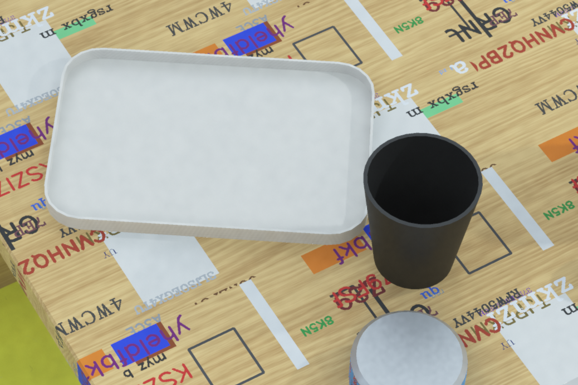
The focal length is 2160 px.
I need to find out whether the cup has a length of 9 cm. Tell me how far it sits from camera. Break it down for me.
Real size ≈ 11.8 cm
Edge pixels: (384, 276), (440, 135)
Size in pixels = √((440 − 384)² + (276 − 135)²) = 152 px
Depth = focal length × real size / size in pixels = 2160 × 11.8 / 152 = 167.7 cm
